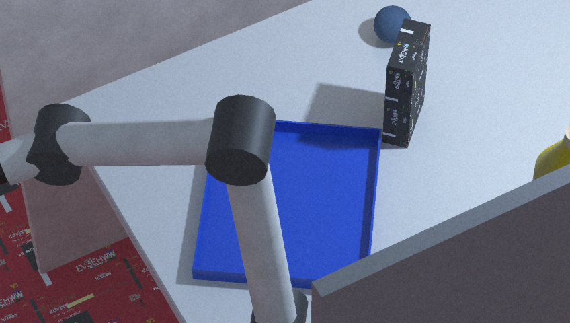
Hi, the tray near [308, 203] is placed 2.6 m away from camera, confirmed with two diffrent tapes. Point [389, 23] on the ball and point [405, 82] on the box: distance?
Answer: About 0.2 m
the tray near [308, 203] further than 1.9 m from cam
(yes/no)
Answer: Yes
